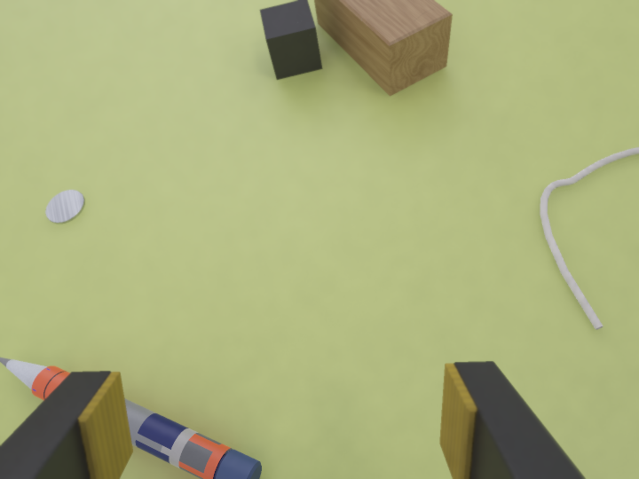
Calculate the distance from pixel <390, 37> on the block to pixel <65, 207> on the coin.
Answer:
20 centimetres
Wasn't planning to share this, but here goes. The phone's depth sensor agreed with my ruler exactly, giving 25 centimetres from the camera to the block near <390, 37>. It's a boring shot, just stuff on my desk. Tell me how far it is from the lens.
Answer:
25 centimetres
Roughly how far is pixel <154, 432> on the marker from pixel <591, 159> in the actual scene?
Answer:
24 centimetres
